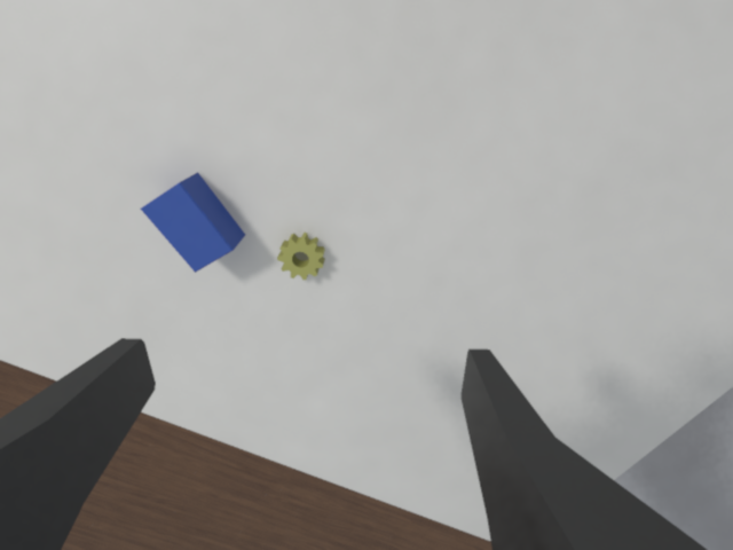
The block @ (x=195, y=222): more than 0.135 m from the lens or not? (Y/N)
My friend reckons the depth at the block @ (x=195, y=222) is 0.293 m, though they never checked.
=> Y
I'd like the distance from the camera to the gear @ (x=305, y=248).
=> 0.22 m
